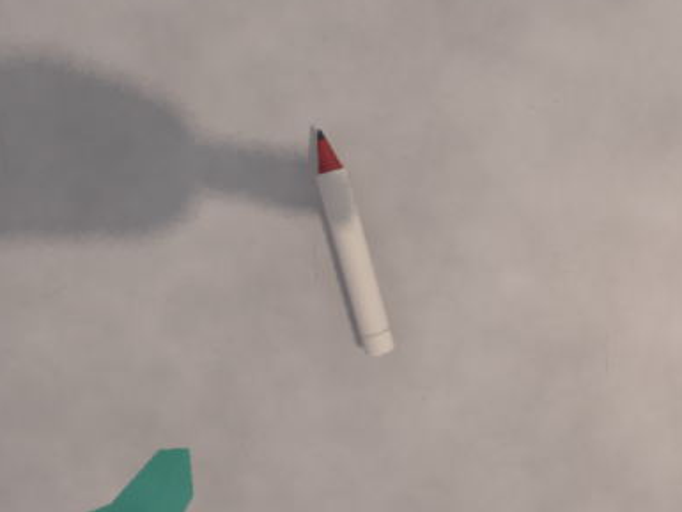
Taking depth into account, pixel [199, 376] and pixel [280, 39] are 17.4 cm apart.
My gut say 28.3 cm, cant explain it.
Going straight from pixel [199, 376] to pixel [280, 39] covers 17.4 cm.
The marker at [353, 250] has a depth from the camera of 29.8 cm.
